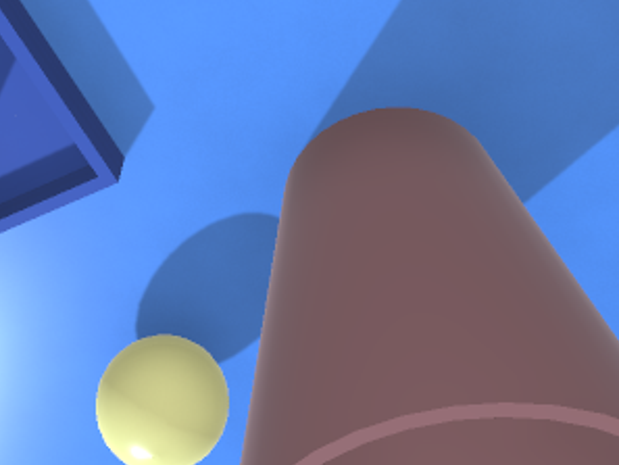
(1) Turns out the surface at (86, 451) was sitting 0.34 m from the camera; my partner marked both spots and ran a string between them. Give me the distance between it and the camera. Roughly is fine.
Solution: 0.34 m.
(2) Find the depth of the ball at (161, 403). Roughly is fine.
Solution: Roughly 0.27 m.
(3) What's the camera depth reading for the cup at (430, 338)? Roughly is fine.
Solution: Roughly 0.16 m.
